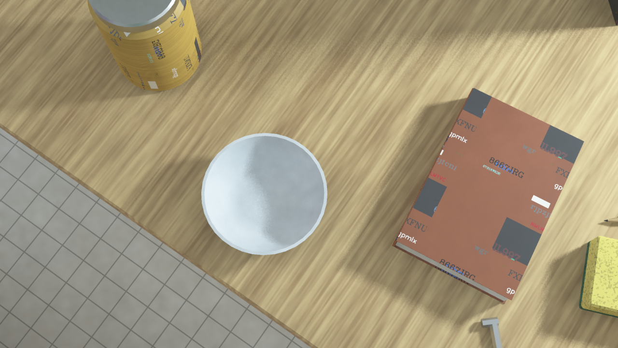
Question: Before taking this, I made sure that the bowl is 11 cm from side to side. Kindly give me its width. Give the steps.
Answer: Actual size = 11.0 cm (your figure)
No estimate is needed, so the answer is 11.0 cm.
